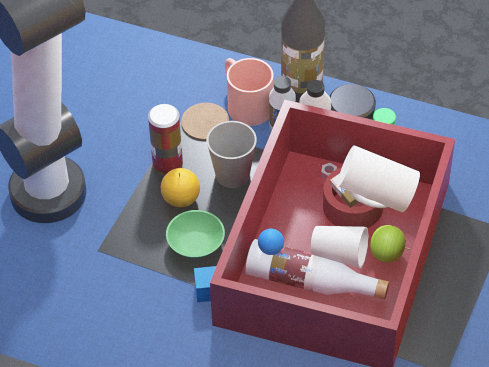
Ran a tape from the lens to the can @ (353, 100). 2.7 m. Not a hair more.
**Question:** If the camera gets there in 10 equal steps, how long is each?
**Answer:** 0.27 m

